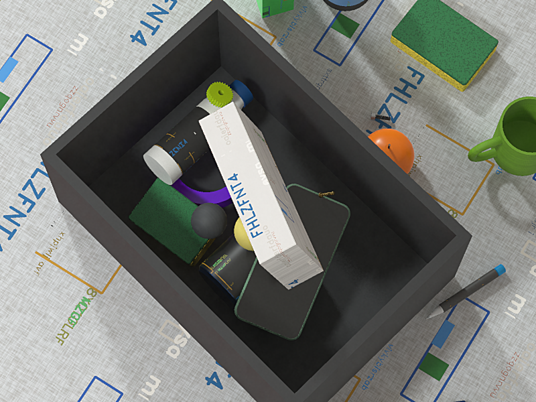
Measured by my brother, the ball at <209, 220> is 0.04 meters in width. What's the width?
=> 0.04 meters
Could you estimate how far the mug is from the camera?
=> 2.03 meters
